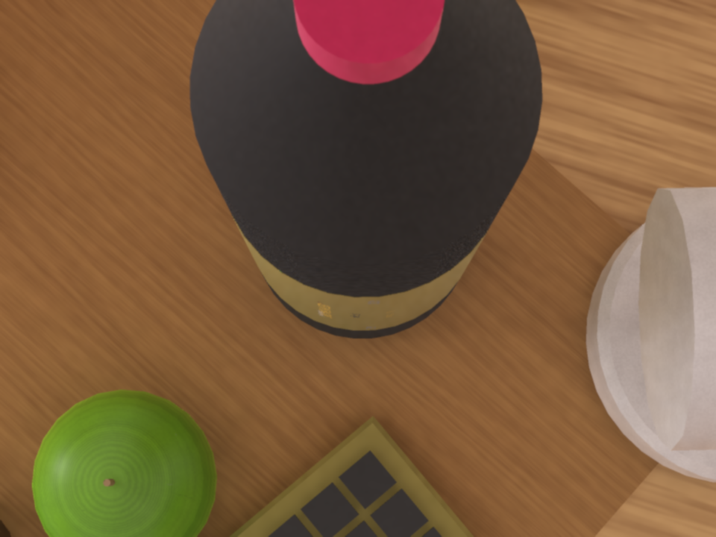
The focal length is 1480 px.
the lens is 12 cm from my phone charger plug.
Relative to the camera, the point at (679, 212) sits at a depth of 46.3 cm.
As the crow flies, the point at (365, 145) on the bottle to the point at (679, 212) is 16.9 cm.
